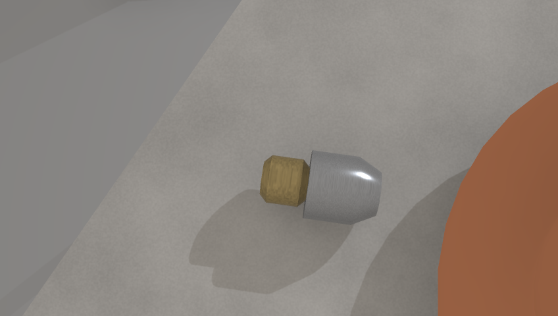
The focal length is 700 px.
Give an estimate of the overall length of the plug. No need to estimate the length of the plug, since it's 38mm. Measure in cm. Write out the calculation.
Real span = 3.8 cm (as stated)
No estimate is needed, so the answer is 3.8 cm.
